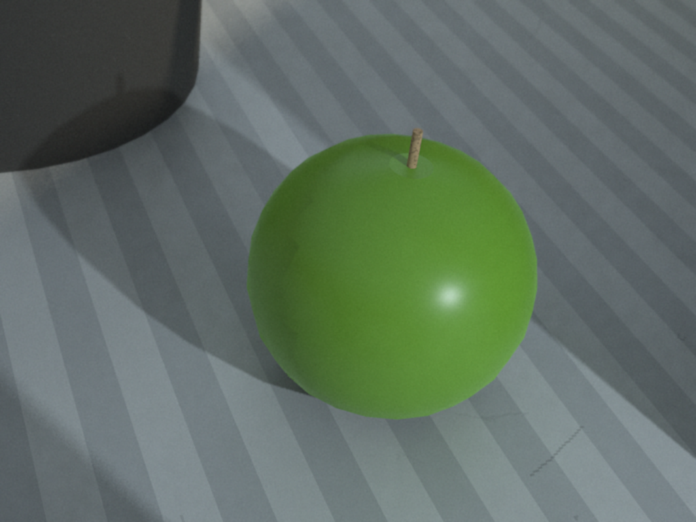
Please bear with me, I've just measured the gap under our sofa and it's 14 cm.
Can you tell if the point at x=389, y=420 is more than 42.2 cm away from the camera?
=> no
